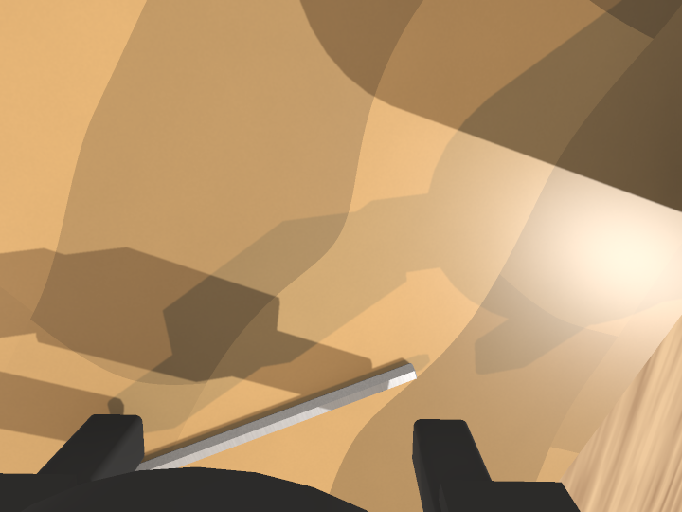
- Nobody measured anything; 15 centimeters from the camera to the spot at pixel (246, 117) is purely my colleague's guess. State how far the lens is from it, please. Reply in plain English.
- The distance from the camera to the spot at pixel (246, 117) is 13 centimeters.
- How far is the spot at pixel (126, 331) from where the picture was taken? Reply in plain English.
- The camera is separated from the spot at pixel (126, 331) by 14.1 centimeters.
